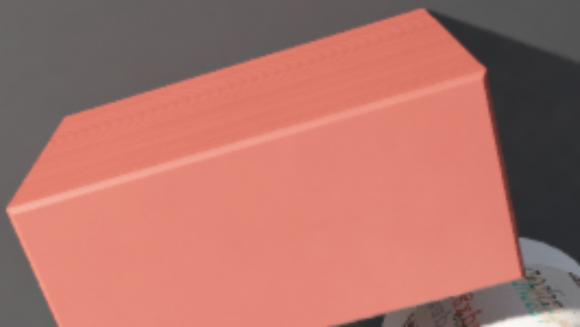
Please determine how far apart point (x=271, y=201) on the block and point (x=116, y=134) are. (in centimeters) about 4 cm
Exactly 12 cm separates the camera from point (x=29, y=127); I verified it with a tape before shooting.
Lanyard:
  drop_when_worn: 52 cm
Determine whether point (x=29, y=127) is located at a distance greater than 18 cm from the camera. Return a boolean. false
